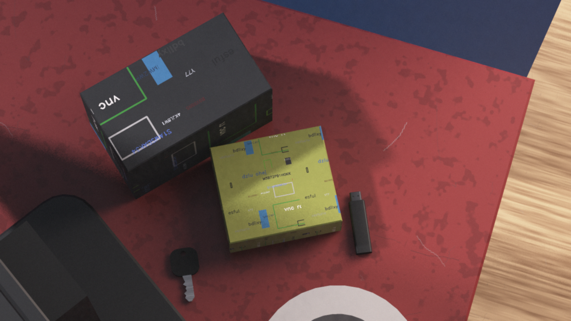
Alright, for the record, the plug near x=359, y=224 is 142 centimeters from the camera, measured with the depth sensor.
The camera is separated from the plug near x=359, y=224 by 142 centimeters.
